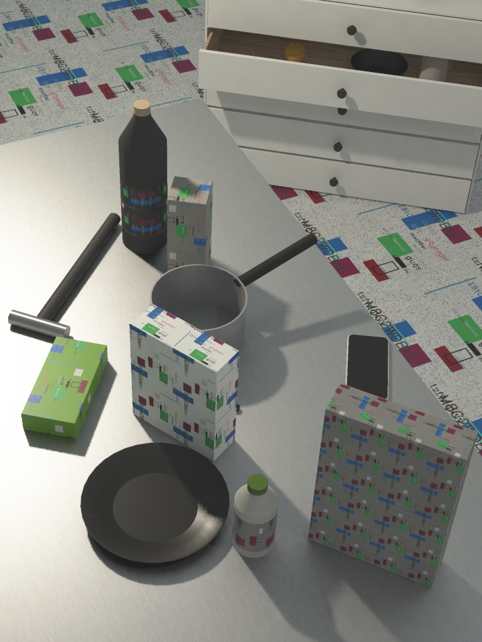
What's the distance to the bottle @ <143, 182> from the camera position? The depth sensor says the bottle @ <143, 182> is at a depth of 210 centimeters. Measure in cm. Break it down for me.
Distance from the camera ≈ 210.0 cm (from the question)
No estimate is needed, so the answer is 210.0 cm.
